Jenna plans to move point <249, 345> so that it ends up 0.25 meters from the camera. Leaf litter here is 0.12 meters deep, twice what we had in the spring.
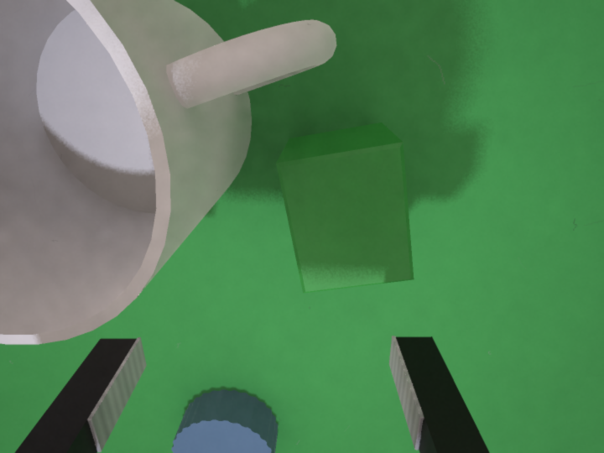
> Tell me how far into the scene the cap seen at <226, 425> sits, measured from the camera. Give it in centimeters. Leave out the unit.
19.7
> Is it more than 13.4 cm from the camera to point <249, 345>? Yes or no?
yes
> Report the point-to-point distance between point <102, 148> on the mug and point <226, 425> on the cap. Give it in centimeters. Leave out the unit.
15
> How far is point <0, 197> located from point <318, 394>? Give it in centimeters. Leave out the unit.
17.5
